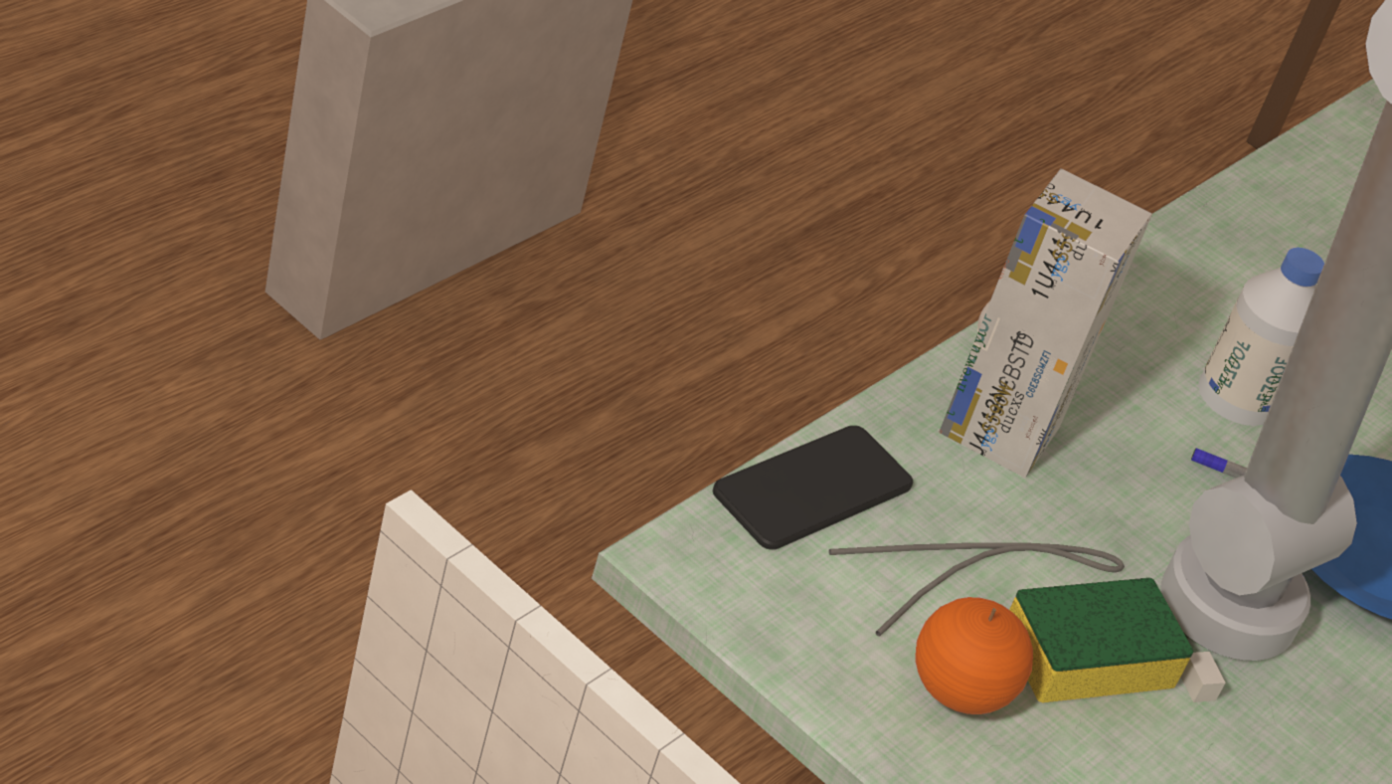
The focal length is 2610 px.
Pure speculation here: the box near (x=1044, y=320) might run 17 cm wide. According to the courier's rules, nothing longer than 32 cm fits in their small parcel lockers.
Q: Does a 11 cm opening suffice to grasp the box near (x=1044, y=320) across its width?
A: Yep
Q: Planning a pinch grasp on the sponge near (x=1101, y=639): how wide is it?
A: Something like 8 cm.
